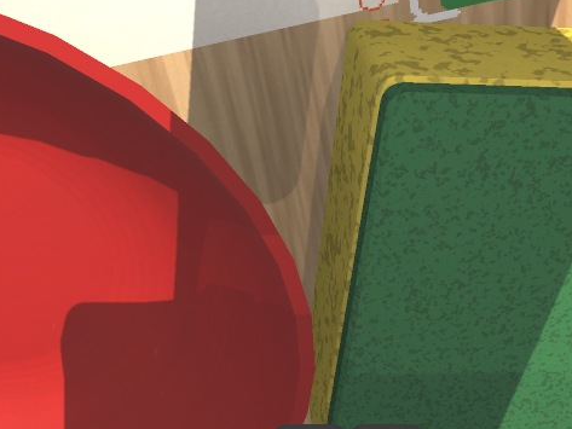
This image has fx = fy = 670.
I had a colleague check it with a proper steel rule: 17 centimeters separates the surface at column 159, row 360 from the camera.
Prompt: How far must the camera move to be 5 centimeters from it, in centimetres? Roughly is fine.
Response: 12 centimeters.

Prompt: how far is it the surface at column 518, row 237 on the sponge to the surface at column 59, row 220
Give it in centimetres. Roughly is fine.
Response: 10 centimeters.

